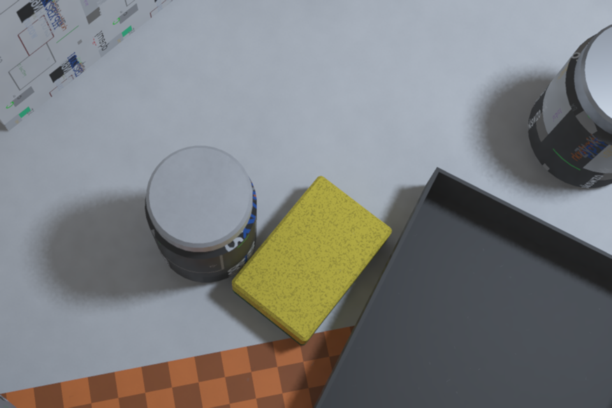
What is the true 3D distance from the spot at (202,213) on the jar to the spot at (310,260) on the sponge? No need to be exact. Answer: 10 cm
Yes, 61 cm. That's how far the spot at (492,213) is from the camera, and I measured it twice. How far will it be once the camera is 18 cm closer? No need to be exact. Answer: 43 cm
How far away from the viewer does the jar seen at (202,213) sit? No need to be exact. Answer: 52 cm
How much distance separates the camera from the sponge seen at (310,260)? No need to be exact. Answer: 58 cm
